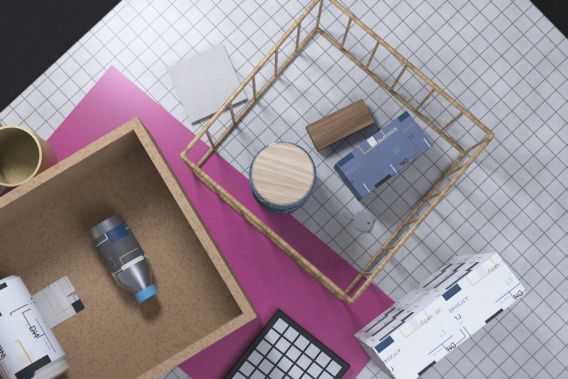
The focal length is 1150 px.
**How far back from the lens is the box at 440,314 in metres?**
1.33 meters

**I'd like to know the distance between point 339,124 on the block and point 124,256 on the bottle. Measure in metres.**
0.35 meters

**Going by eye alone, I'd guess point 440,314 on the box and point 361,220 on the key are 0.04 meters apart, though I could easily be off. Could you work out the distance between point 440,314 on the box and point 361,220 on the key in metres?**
0.33 meters

